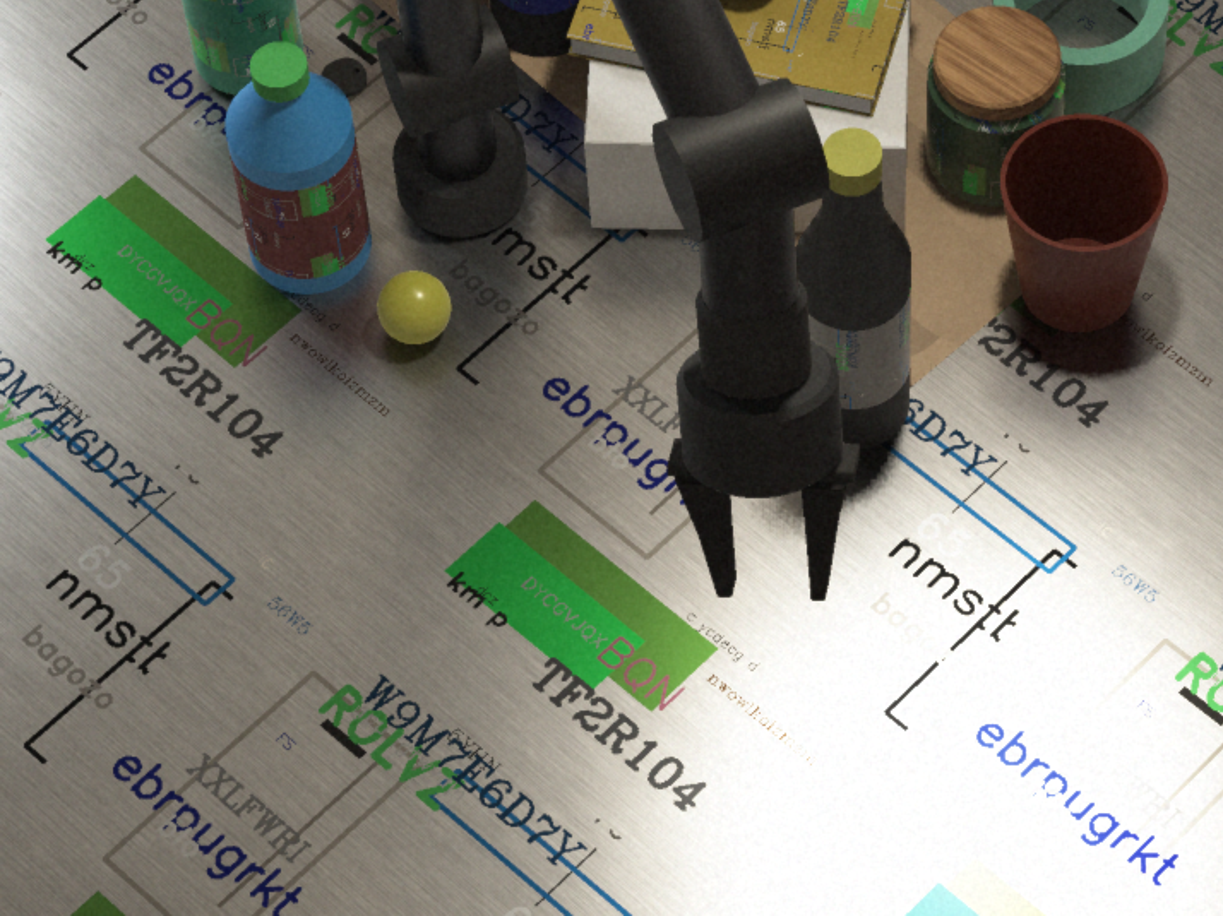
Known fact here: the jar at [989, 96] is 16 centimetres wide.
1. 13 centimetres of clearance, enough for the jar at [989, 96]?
no
